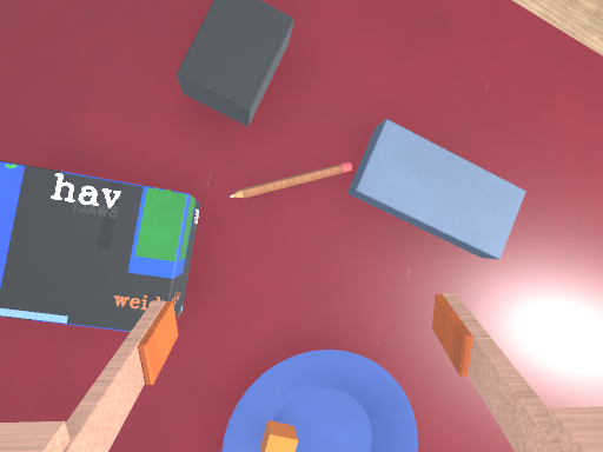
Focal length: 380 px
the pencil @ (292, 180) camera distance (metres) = 0.29
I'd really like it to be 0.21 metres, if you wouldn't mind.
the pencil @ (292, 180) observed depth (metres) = 0.29
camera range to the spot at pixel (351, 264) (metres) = 0.303
